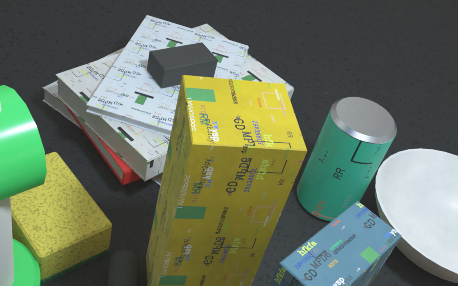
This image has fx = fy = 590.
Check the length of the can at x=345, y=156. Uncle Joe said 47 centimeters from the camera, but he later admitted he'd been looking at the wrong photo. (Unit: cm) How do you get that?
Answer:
Distance ≈ 59.1 cm
Opposite edges: (315, 216), (373, 101)
Apparent span = √((373 - 315)² + (216 - 101)²) = 129 px
Physical span = distance × apparent span / focal length = 59.1 × 129 / 590 = 12.9 cm
